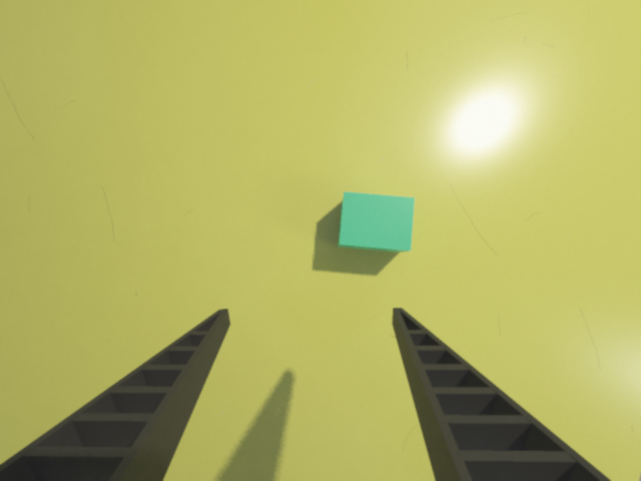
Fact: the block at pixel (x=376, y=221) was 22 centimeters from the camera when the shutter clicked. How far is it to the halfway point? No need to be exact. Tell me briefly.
Going by the figure you gave, it's 11 centimeters.

